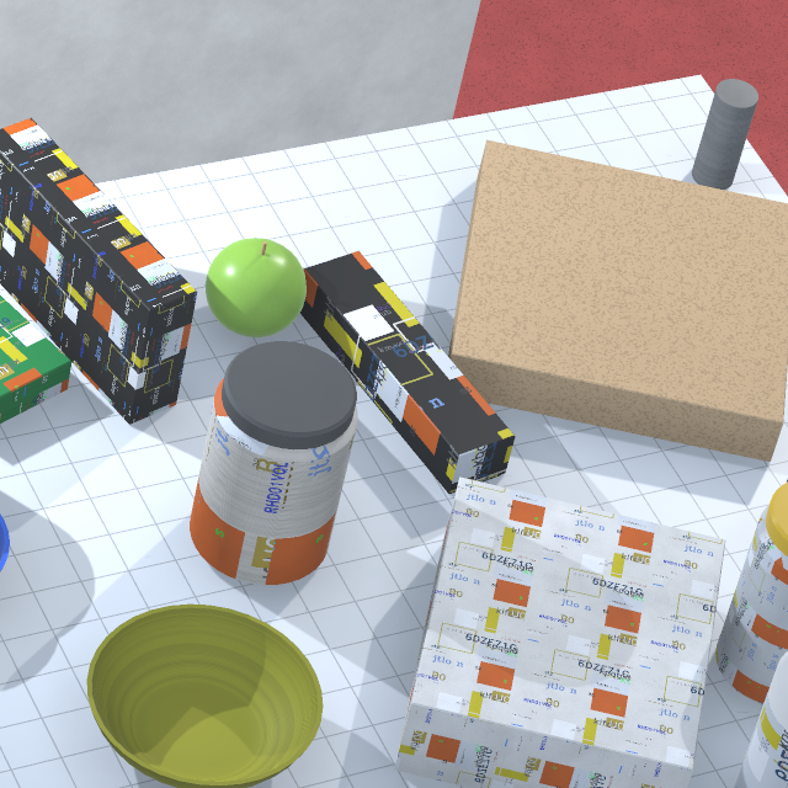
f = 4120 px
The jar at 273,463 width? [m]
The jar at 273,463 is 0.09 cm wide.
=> It looks closer to 0.09 metres, so I'd double-check that 0.09 cm.
